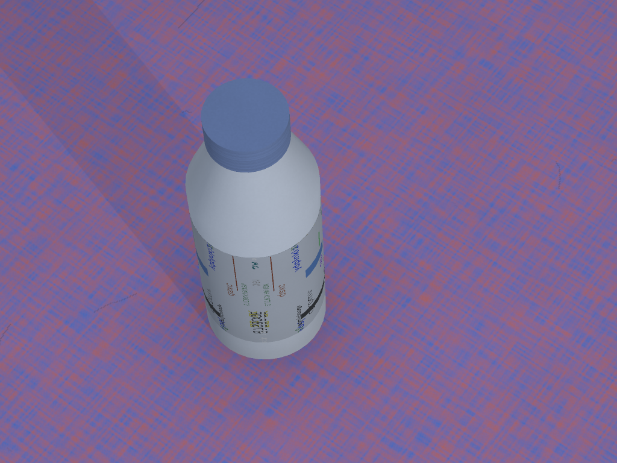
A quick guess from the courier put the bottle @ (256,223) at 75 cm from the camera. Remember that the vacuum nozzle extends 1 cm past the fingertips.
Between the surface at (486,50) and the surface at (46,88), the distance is 19.5 cm.
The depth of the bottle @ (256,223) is 60.7 cm.
